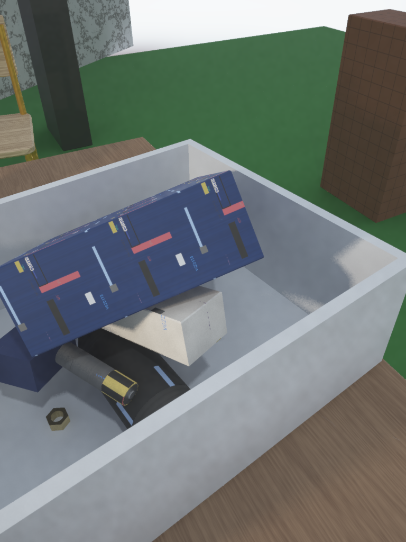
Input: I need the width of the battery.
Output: Around 18 mm
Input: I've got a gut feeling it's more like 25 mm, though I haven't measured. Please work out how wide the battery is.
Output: Around 18 mm
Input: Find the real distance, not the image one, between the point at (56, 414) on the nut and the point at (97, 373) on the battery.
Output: Around 82 mm
